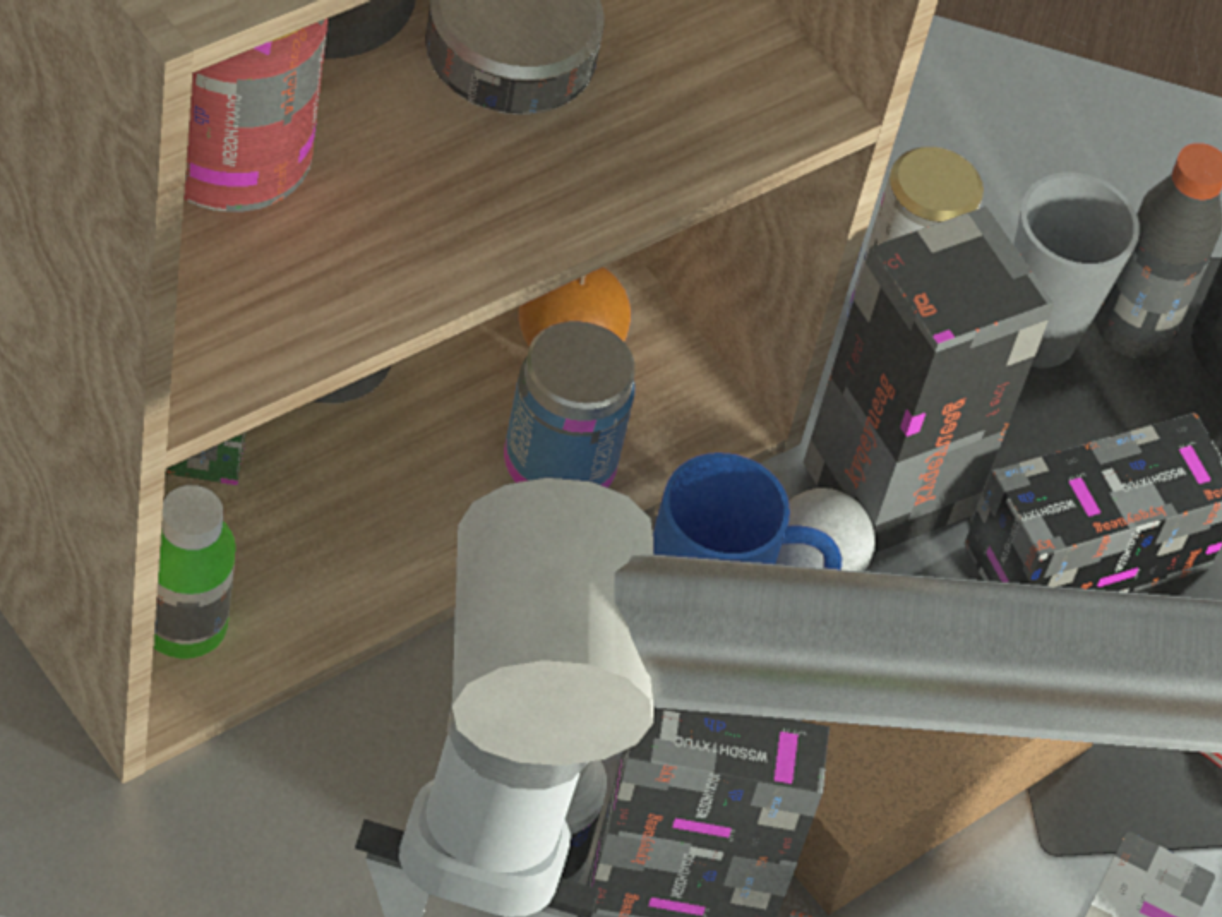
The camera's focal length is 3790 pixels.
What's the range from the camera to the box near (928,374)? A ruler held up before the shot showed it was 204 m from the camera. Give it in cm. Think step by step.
204 m can't be right, so I'll go by the picture.
Actual size ≈ 19.0 cm
Endpoints: (869, 518), (988, 207)
Size in the image = √((988 - 869)² + (518 - 207)²) = 333 px
Depth = focal length · actual size / size in the image = 3790 · 19.0 / 333 = 216.2 cm
